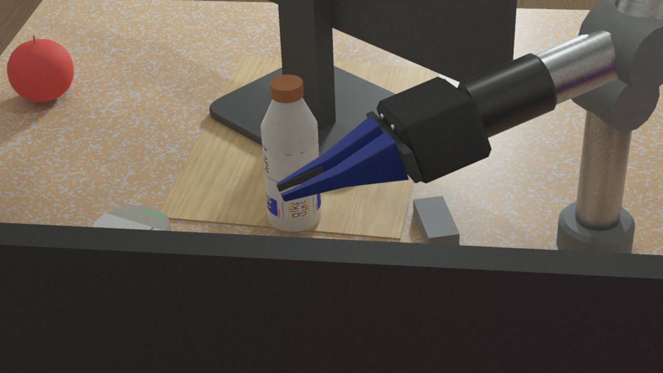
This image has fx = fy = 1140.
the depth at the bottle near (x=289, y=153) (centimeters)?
Somewhere near 105 centimeters.
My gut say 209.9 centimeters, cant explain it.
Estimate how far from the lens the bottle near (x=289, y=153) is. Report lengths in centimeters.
Roughly 105 centimeters.
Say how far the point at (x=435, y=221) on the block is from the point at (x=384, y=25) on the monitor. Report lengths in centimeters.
About 20.2 centimeters.
